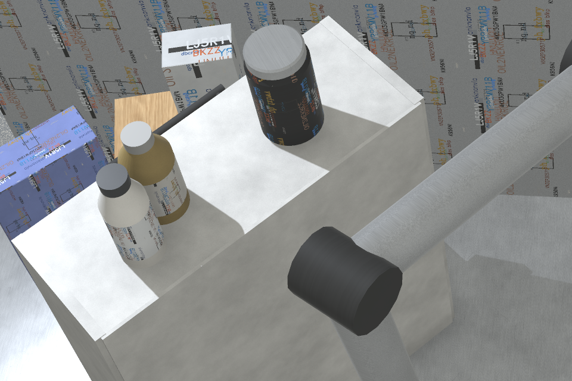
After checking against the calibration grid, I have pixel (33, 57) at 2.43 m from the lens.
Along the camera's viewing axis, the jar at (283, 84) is 1.45 m out.
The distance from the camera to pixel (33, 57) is 2.43 m.
